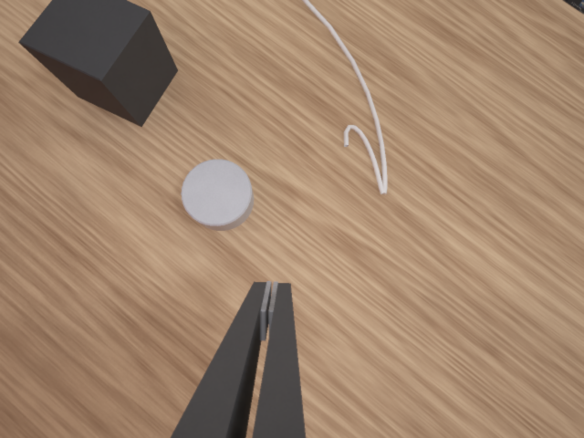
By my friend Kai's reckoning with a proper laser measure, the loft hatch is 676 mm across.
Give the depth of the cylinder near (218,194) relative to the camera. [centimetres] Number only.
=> 19.6
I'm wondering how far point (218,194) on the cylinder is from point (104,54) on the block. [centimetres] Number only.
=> 10.5
